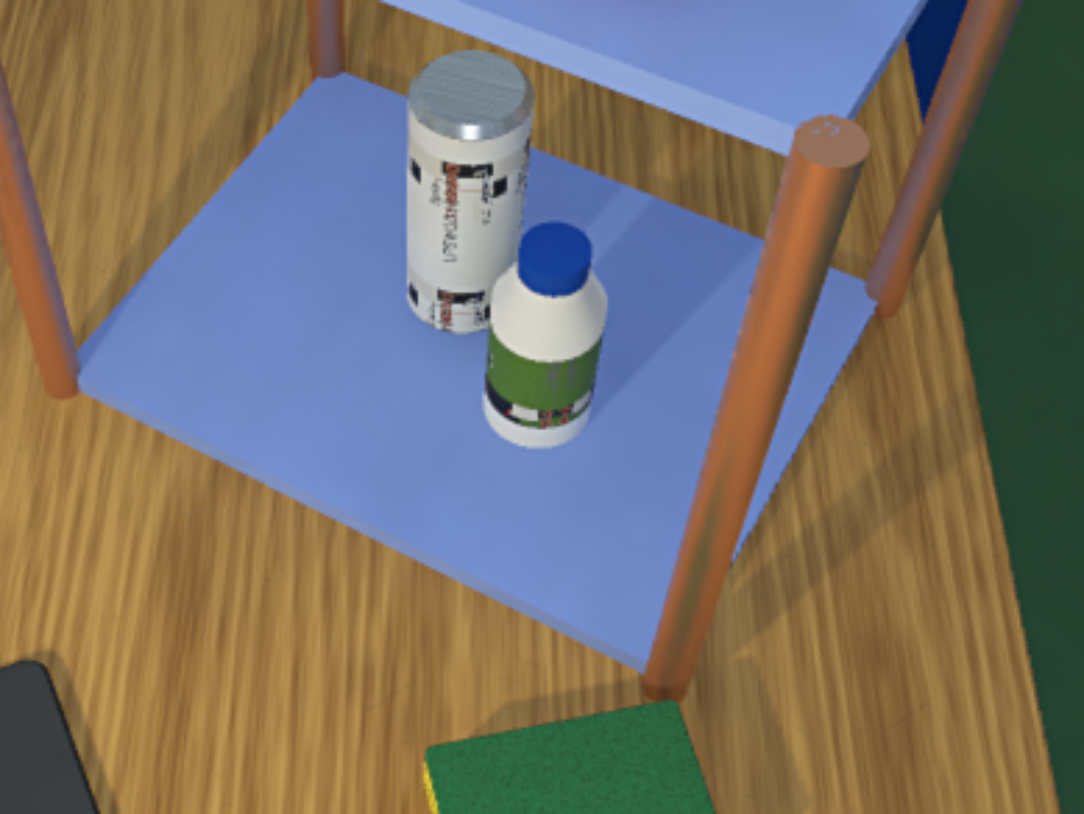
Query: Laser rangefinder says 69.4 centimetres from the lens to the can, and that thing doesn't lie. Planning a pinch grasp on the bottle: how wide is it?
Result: 4.7 centimetres
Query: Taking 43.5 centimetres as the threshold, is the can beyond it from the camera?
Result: yes
